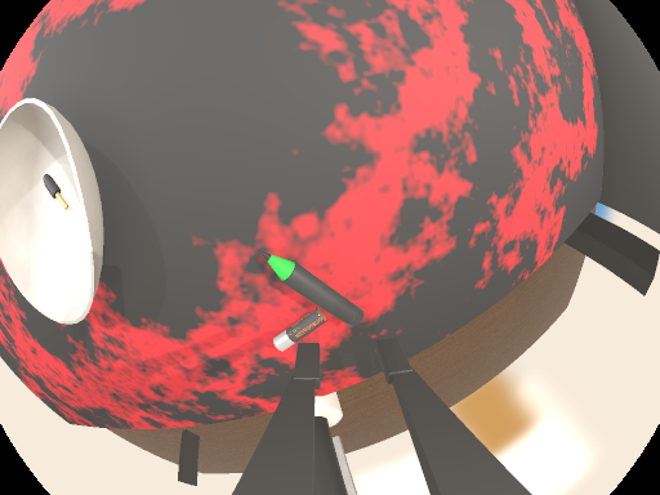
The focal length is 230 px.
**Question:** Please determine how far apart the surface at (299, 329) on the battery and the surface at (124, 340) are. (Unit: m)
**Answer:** The distance is about 0.2 metres.

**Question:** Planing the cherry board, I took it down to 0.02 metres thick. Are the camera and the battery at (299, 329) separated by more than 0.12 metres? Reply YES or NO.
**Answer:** YES

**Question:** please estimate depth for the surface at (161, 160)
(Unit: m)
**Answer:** It's roughly 0.12 metres from the lens.

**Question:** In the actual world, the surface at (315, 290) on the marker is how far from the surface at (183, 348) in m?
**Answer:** Somewhere around 0.15 metres.

